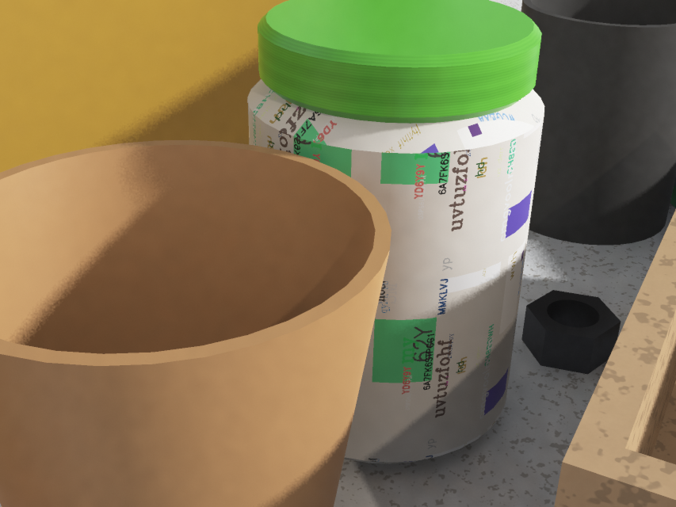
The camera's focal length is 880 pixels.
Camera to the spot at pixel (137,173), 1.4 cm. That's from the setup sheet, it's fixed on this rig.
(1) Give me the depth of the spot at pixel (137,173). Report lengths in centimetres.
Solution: About 20.1 cm, going by the photo. Is 1.4 cm a typo?
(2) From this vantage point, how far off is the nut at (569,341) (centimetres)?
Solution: about 27.4 cm
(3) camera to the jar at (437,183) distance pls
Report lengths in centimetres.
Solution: about 19.4 cm
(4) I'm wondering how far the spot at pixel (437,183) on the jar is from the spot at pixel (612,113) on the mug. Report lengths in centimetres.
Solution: about 15.9 cm
